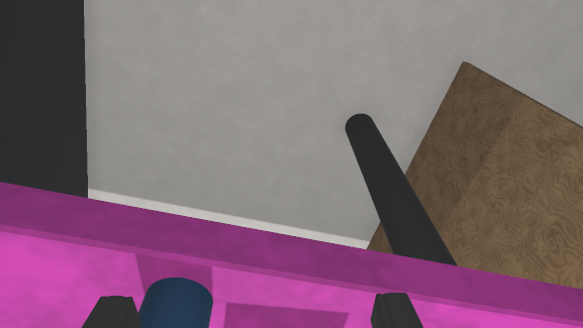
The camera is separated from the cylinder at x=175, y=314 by 14.5 cm.
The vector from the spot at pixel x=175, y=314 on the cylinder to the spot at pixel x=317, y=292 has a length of 6.6 cm.
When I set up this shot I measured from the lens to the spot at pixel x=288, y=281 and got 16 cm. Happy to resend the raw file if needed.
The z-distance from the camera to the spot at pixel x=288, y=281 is 16 cm.
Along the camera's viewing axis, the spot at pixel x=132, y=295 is 16.1 cm out.
